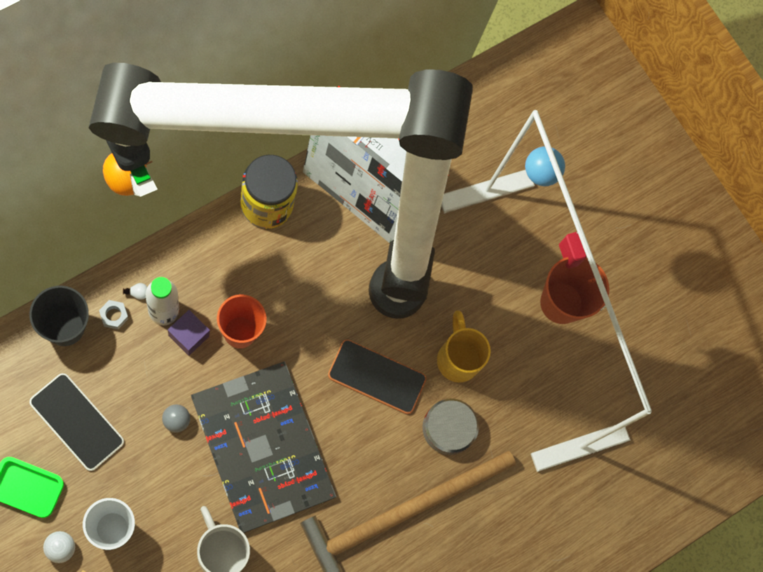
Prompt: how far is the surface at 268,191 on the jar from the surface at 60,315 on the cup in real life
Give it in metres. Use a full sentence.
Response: The straight-line distance between the surface at 60,315 on the cup and the surface at 268,191 on the jar is 0.38 m.

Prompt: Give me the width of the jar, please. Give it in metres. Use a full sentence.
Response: The width across the jar works out to 0.08 m.

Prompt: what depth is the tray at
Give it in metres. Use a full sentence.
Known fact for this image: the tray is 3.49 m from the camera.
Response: The tray sits 3.49 m from the camera.

